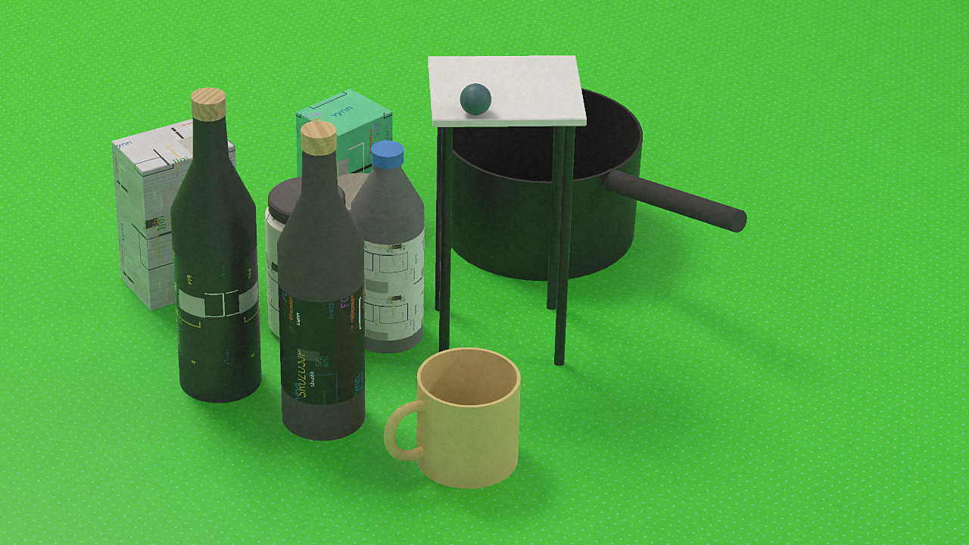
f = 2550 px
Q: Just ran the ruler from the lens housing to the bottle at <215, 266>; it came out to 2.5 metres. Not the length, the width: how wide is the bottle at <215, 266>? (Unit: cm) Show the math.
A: Depth ≈ 250.0 cm (given)
Opposite edges: (172, 247), (256, 243)
Size in pixels = √((256 − 172)² + (247 − 243)²) = 84 px
Real size = depth × size in pixels / focal length = 250.0 × 84 / 2550 = 8.2 cm
